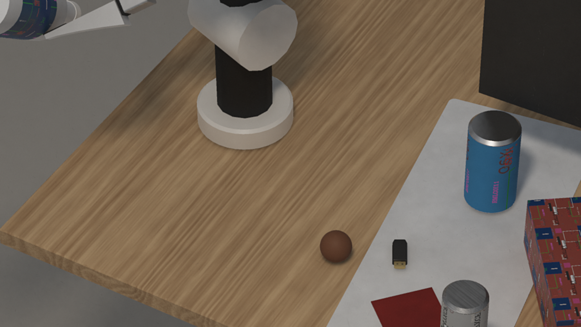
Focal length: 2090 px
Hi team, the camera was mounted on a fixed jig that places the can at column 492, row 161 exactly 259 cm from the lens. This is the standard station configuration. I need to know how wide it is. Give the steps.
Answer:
Depth: about 259.0 cm, as given
Opposite edges: (466, 159), (518, 163)
Size in pixels = sqrt((518 - 466)^2 + (163 - 159)^2) = 52 px
Real size = depth * size in pixels / focal length = 259.0 * 52 / 2090 = 6.4 cm
